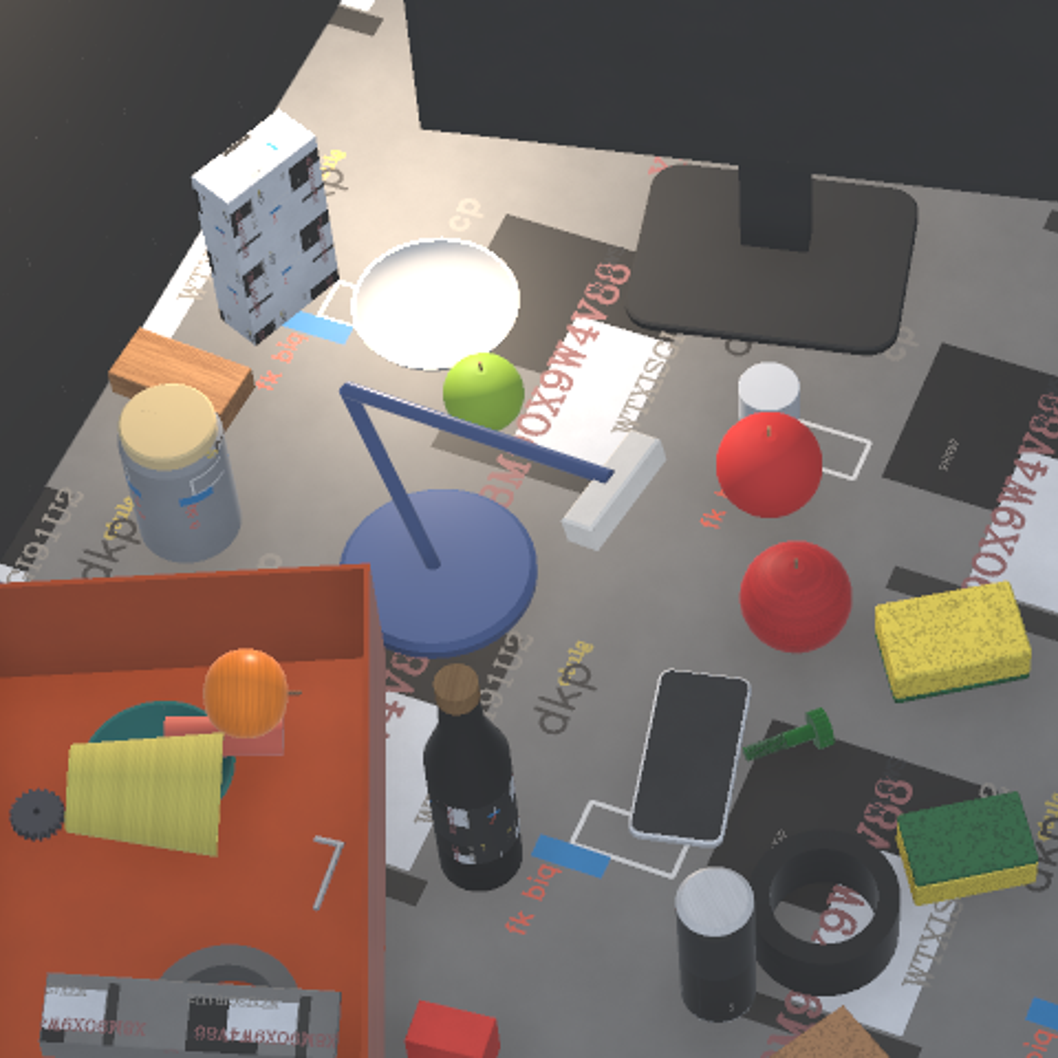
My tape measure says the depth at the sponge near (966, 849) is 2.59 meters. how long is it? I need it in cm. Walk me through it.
Depth ~ 259.0 cm, as given
Edges: (903, 861), (1031, 835)
Size in pixels = sqrt((1031 - 903)**2 + (861 - 835)**2) = 131 px
Focal length ~ 3650 px
Actual size = depth * size in pixels / focal length = 259.0 * 131 / 3650 = 9.3 cm
